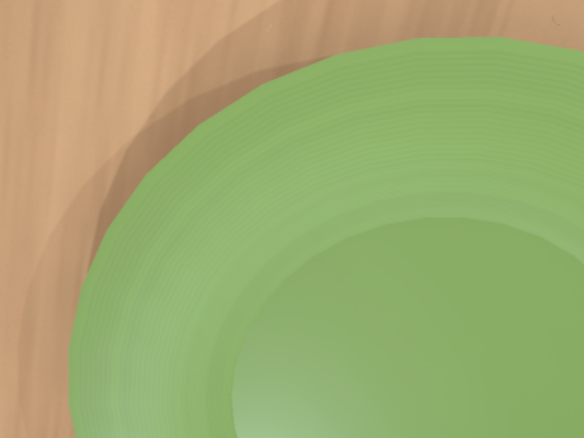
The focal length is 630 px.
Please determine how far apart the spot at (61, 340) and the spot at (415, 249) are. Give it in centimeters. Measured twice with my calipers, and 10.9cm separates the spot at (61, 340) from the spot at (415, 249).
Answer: 10.9
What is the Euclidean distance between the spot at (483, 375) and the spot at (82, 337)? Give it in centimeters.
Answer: 11.4
